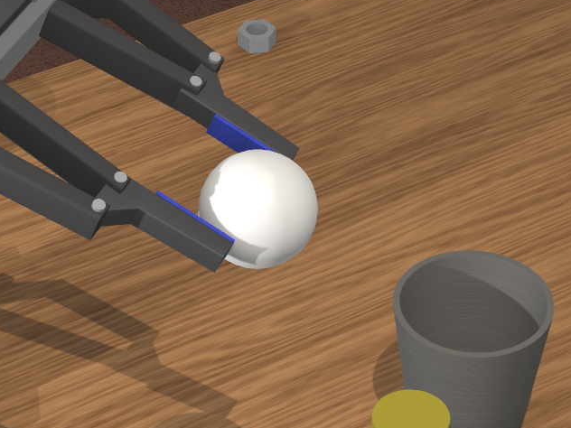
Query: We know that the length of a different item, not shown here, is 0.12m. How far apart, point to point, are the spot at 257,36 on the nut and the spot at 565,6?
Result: Approximately 0.189m.
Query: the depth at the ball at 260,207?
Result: Looks like 0.722m.
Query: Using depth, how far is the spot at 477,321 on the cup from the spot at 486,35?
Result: roughly 0.302m
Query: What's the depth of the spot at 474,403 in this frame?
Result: The depth is 0.893m.
